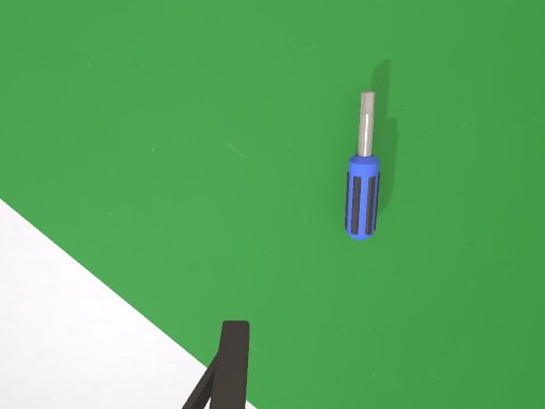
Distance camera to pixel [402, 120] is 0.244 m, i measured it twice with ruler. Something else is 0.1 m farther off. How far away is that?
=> 0.344 m
